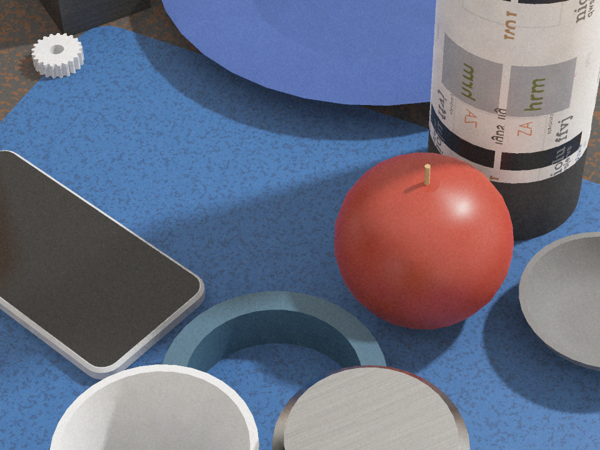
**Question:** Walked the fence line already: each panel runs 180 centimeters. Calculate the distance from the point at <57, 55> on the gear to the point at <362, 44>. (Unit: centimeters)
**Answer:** 16.4

